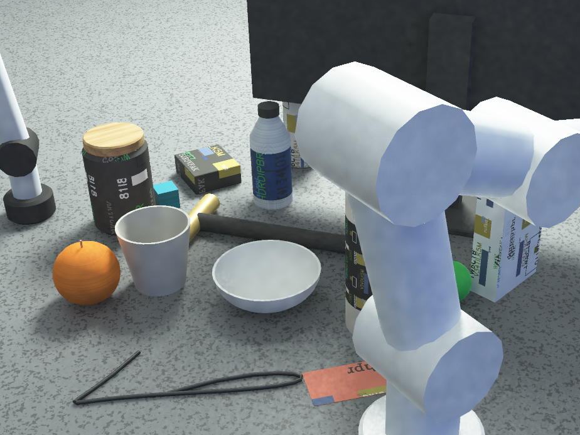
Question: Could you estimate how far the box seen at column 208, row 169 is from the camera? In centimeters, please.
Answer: 130.6 cm

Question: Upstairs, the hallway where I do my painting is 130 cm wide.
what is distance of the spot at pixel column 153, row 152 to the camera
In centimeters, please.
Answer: 143.2 cm

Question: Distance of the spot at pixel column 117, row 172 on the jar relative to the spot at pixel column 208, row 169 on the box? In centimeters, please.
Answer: 18.5 cm

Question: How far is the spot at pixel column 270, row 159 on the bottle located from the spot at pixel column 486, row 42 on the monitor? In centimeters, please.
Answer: 33.1 cm

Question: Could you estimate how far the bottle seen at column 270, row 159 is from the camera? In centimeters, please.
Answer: 121.7 cm

